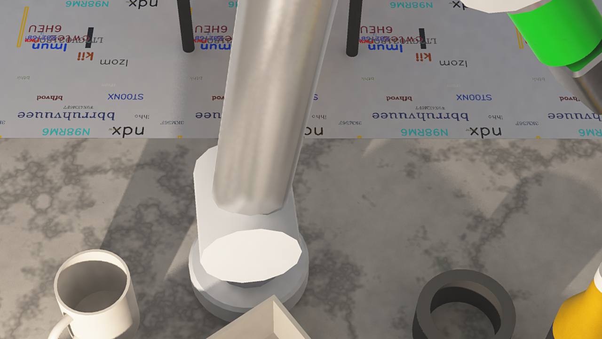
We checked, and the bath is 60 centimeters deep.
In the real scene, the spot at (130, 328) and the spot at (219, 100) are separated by 121 centimeters, point to point.
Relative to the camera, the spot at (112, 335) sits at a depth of 104 centimeters.
